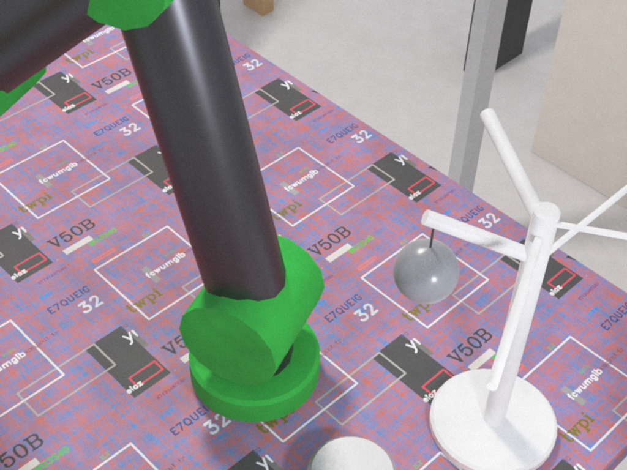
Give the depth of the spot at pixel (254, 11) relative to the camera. 126.1 inches
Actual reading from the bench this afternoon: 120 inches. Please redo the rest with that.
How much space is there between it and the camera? 120 inches
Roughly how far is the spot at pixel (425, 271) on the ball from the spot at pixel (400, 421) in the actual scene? 9.2 inches
